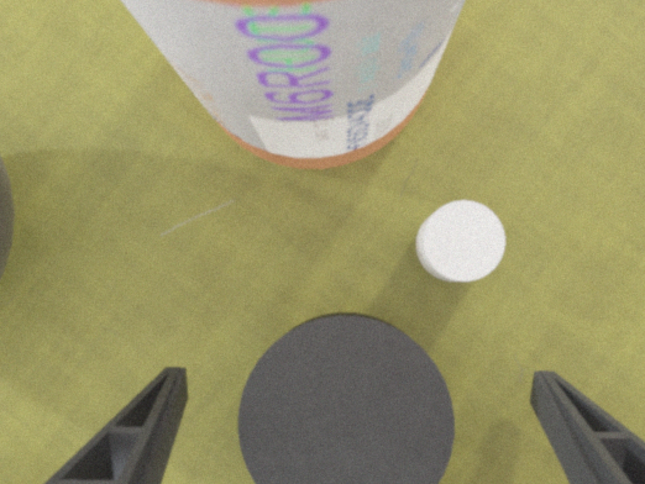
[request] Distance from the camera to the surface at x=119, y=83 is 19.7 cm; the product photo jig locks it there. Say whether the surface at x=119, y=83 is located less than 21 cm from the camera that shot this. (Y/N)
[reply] Y
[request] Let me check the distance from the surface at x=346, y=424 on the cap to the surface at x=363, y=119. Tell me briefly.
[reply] It comes to 7.4 cm.
